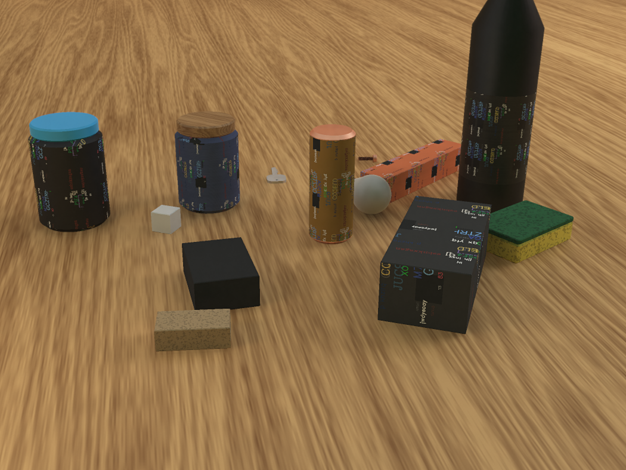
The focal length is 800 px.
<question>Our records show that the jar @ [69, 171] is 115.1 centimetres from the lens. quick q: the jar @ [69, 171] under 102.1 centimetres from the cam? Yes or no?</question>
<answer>No</answer>
